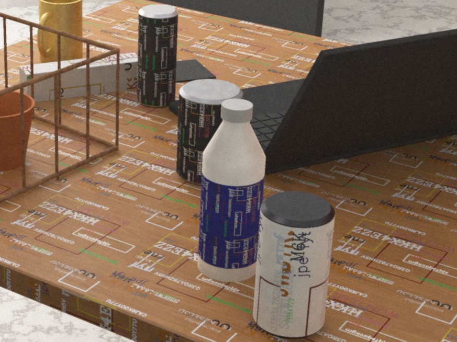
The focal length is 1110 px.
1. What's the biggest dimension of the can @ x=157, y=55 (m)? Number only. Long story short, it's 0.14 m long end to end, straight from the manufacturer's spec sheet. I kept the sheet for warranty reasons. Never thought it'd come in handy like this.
0.14
